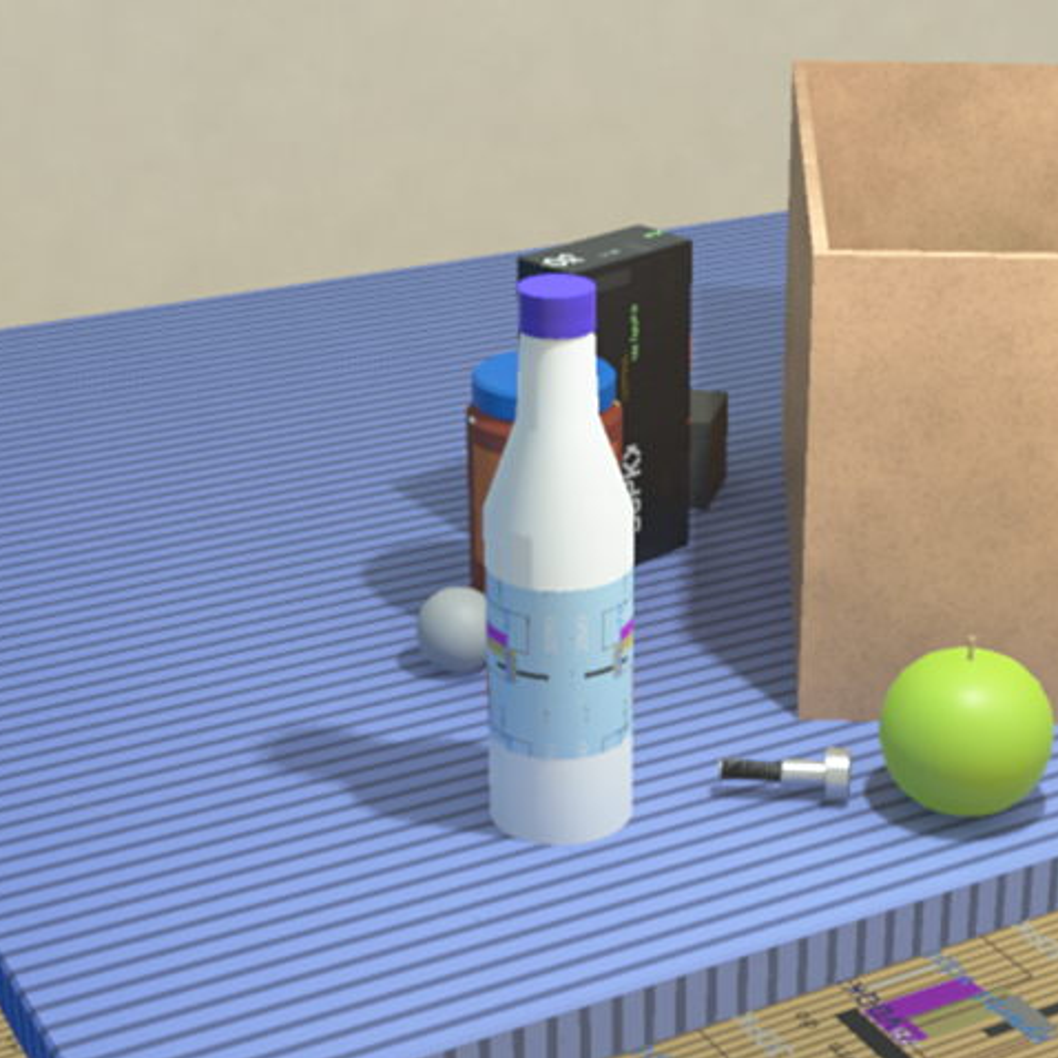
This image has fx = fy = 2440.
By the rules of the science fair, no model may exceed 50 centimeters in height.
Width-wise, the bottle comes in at 6 centimeters.
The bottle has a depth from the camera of 96 centimeters.
